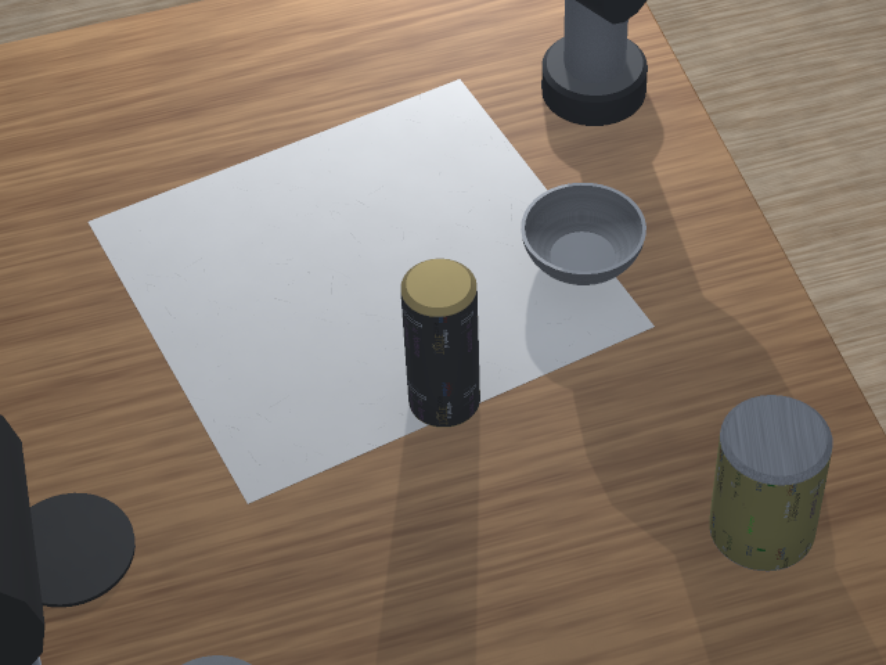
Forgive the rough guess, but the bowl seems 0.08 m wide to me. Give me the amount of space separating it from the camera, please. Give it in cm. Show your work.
Actual size ≈ 9.5 cm
Edges: (522, 234), (645, 234)
Size in the image = 645 − 522 = 123 px
Focal length ≈ 2010 px
Depth = focal length × actual size ÷ size in the image = 2010 × 9.5 ÷ 123 = 155.2 cm
